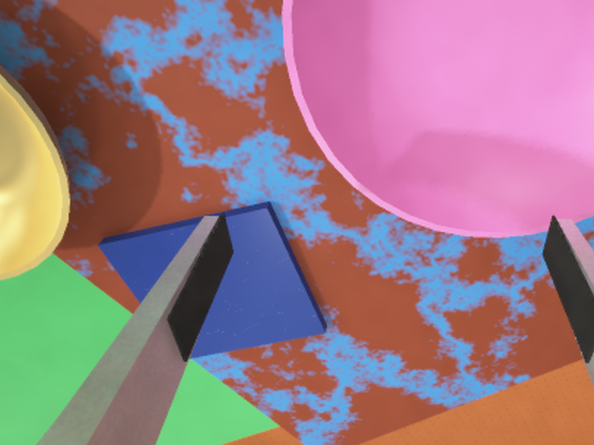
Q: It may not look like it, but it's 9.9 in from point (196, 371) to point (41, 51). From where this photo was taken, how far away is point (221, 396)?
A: approx. 16.2 in
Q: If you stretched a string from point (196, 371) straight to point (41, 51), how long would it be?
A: 9.9 in
